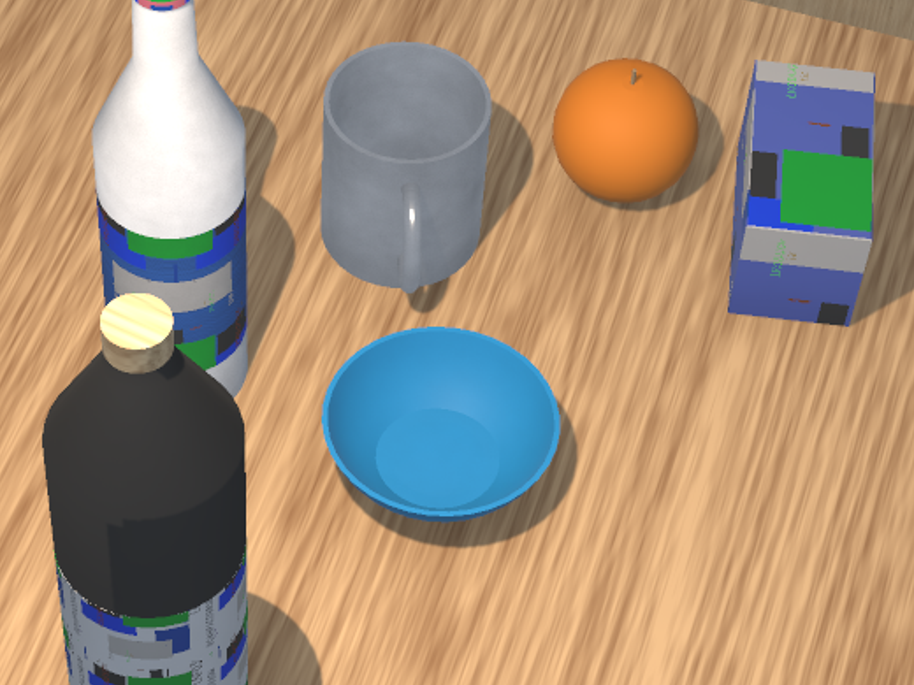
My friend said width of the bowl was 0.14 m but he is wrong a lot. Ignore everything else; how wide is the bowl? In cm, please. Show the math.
Depth ≈ 143.1 cm
Edge pixels: (322, 424), (558, 424)
Size in the image = 558 - 322 = 236 px
Focal length ≈ 2690 px
Real size = depth · size in the image / focal length = 143.1 · 236 / 2690 = 12.6 cm
